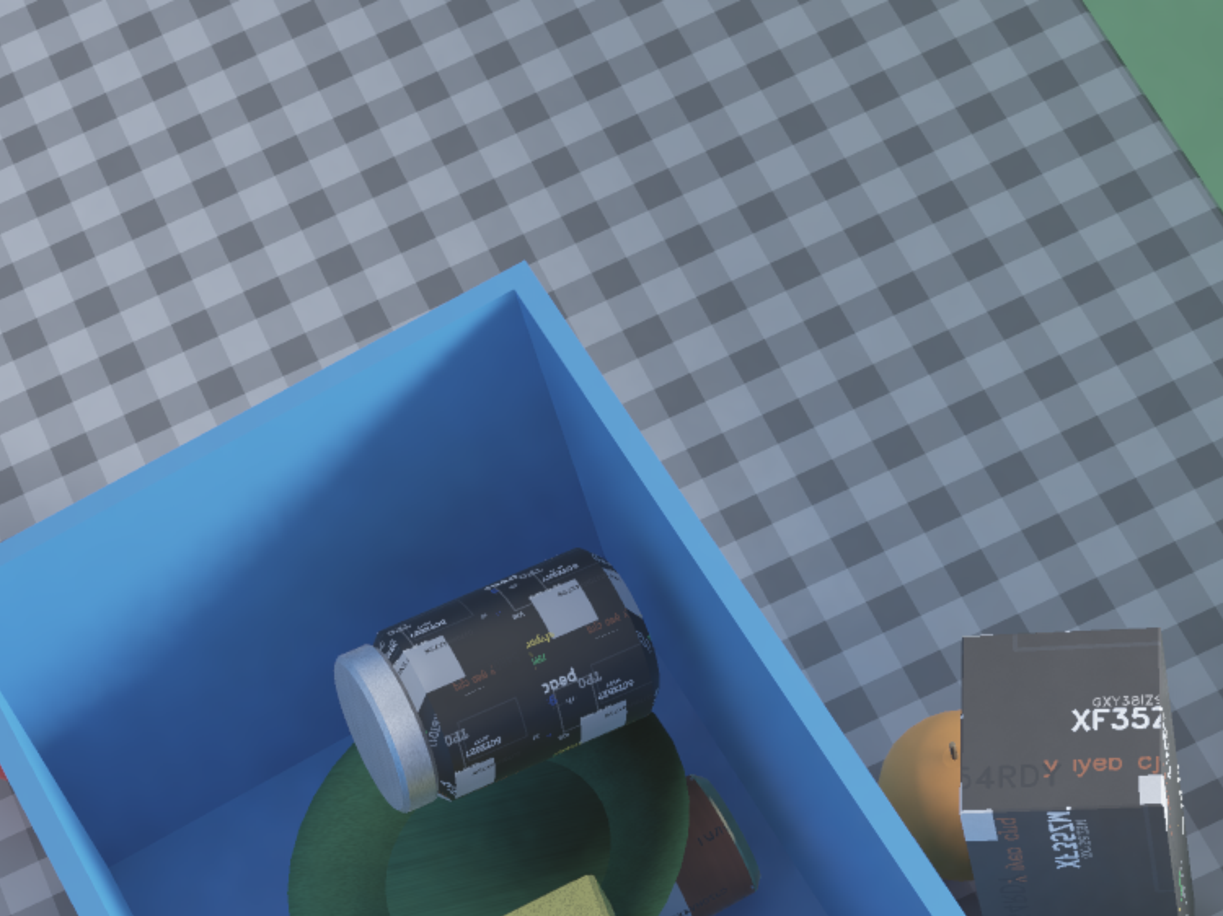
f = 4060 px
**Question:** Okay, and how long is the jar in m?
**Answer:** 0.12 m

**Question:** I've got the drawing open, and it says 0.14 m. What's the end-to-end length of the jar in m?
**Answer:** 0.14 m

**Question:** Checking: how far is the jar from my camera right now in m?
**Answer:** 1.79 m

